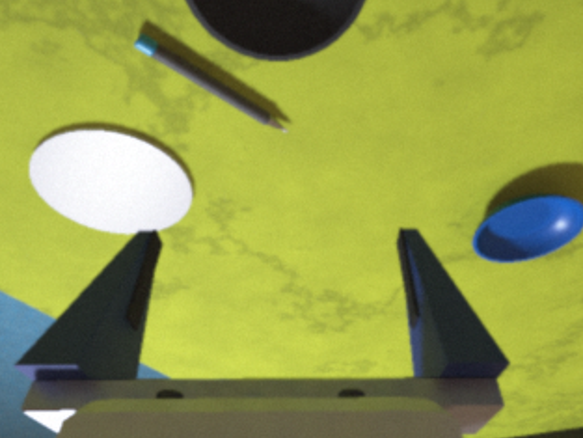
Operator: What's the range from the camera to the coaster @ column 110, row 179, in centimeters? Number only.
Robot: 29
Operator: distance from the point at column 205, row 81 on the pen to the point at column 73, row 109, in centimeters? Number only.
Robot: 8
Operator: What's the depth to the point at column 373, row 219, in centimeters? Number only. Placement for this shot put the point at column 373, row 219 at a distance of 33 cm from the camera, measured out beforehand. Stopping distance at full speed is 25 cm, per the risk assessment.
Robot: 33
